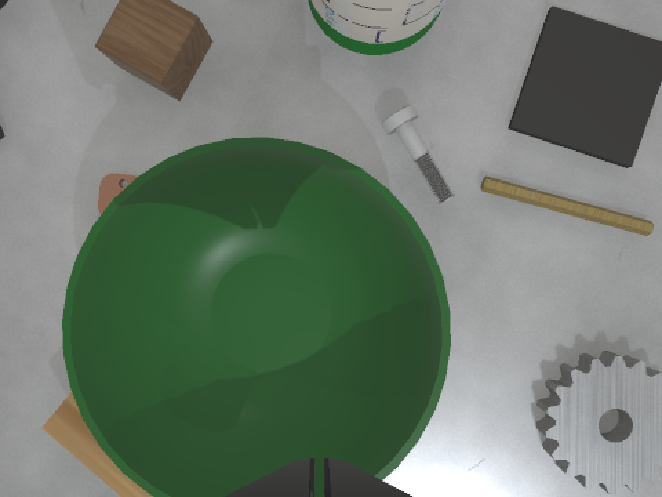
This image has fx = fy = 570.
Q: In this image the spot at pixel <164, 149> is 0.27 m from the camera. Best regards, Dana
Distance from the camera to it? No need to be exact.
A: 0.27 m
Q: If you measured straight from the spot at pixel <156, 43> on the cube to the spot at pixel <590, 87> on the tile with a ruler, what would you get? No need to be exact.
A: 0.2 m
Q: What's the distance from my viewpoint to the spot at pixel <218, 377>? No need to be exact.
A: 0.27 m
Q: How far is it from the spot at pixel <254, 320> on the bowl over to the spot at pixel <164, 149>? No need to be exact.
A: 0.09 m
